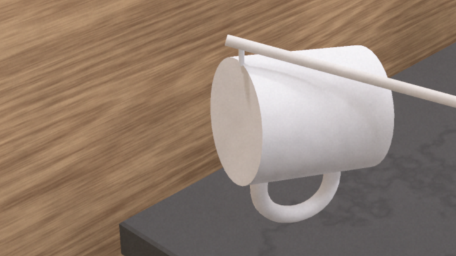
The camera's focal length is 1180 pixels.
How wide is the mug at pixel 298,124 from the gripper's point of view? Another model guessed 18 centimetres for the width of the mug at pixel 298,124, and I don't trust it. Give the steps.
Depth ≈ 66.6 cm
Edges: (211, 123), (372, 166)
Size in the image = √((372 − 211)² + (166 − 123)²) = 167 px
Real size = depth × size in the image / focal length = 66.6 × 167 / 1180 = 9.4 cm
